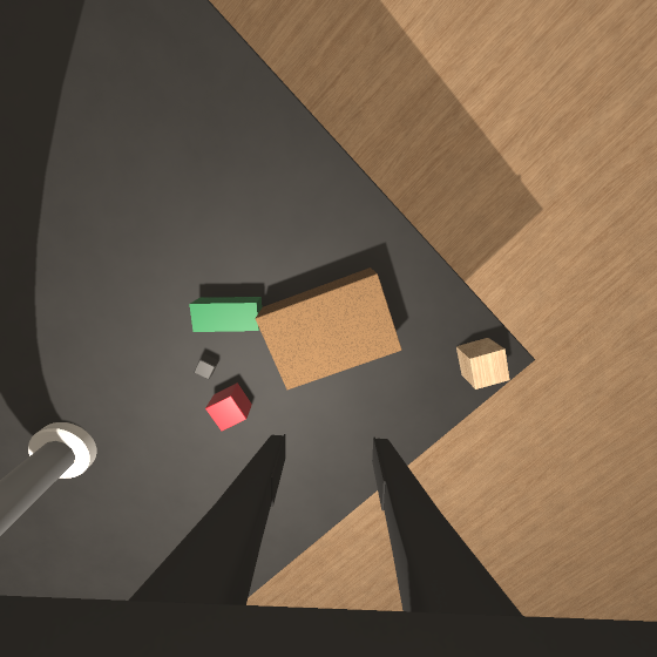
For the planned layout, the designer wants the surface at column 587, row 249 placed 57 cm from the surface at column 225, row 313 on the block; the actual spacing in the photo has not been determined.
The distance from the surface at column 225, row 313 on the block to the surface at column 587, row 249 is 120.3 cm.
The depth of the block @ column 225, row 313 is 44 cm.
